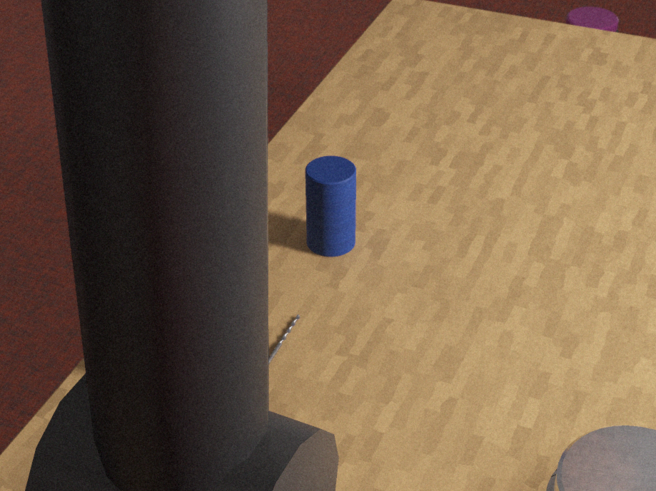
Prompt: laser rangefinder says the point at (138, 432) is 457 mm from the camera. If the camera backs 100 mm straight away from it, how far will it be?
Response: 557 mm

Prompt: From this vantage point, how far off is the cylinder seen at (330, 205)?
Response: 800 mm

